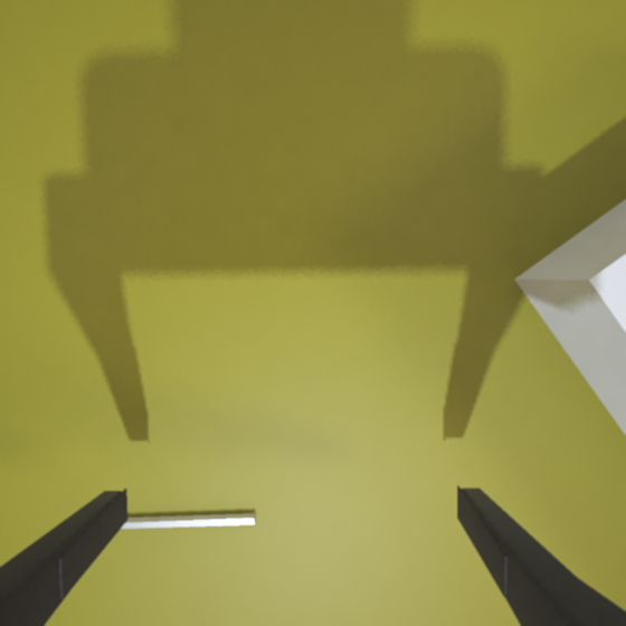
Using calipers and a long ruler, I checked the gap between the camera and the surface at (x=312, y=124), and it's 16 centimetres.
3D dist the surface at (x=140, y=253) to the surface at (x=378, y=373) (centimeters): 8.9
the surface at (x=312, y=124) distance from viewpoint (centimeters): 16
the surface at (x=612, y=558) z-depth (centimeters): 16.9
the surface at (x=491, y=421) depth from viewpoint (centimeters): 16.6
